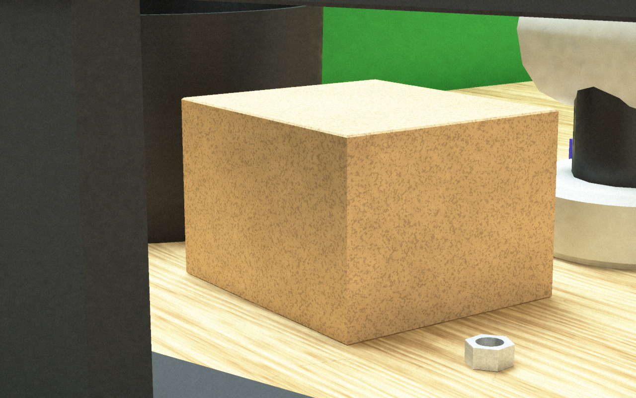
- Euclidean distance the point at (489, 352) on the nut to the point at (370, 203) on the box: 72mm.
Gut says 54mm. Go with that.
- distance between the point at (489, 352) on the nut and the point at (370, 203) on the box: 72mm.
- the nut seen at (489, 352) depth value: 462mm.
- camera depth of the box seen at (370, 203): 485mm.
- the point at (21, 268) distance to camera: 369mm.
